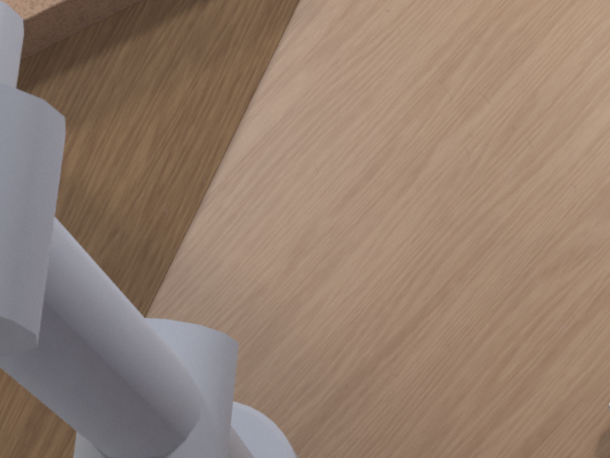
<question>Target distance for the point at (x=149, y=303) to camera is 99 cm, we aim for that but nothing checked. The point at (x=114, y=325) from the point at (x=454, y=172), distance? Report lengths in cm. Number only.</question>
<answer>45.6</answer>
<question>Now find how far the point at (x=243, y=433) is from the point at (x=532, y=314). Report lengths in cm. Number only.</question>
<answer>19.3</answer>
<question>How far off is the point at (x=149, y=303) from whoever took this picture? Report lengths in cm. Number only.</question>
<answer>131</answer>
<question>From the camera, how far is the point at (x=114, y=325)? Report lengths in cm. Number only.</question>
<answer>89.9</answer>
